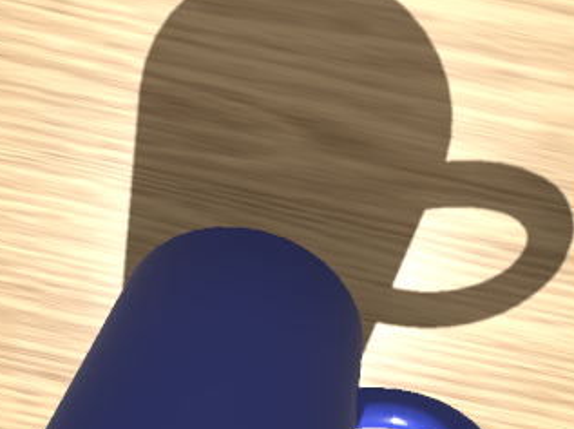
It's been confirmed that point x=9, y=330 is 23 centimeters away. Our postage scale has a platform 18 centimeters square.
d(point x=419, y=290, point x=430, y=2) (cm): 7
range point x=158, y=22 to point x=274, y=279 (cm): 6.1
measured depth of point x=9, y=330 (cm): 23
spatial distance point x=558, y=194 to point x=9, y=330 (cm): 14.8
